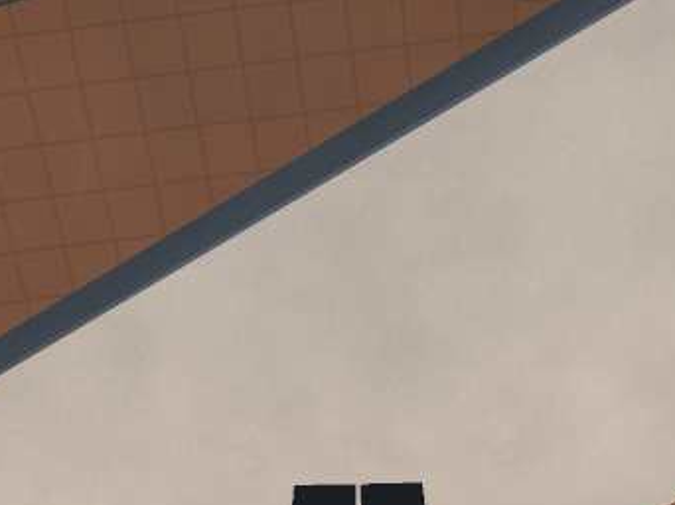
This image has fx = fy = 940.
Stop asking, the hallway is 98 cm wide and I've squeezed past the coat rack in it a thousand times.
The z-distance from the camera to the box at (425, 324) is 19 cm.
